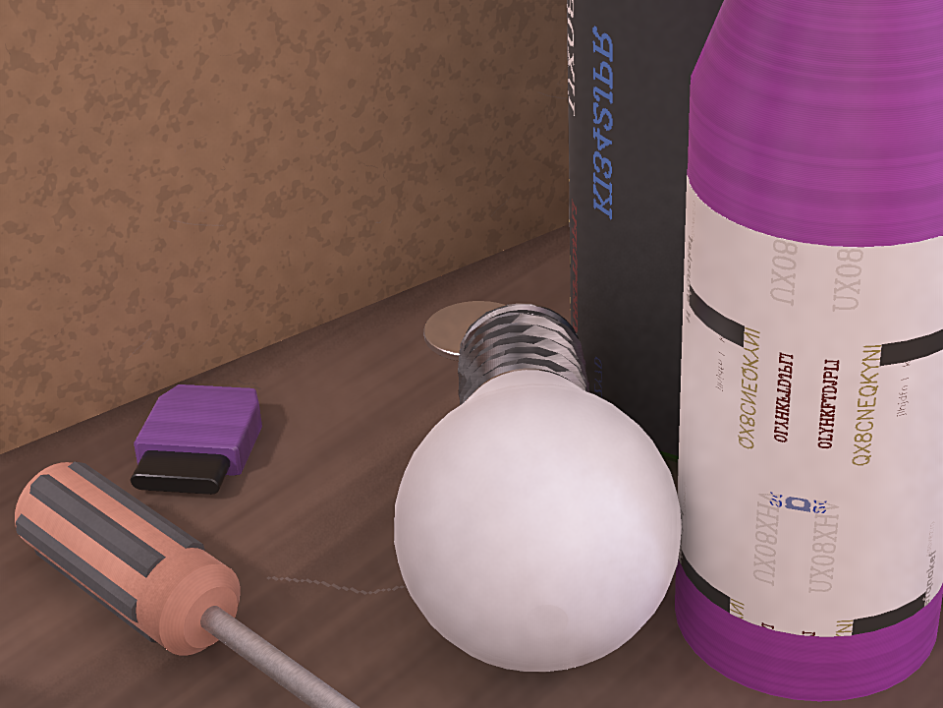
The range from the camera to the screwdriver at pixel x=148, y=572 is 307 mm.
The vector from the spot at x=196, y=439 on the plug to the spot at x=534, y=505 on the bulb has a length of 107 mm.
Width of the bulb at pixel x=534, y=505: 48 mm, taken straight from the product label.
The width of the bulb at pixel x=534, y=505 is 48 mm.
